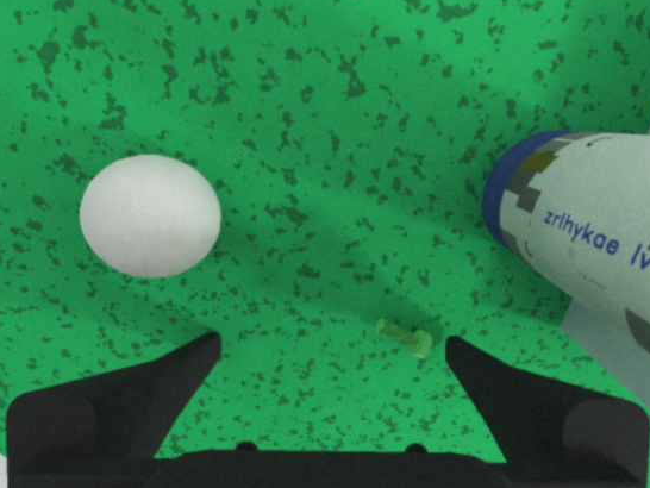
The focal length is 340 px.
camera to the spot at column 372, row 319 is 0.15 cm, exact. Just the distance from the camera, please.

That 0.15 cm doesn't fit this picture. I'd estimate 0.151 m.

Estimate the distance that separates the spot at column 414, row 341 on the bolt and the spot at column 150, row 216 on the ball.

0.113 m

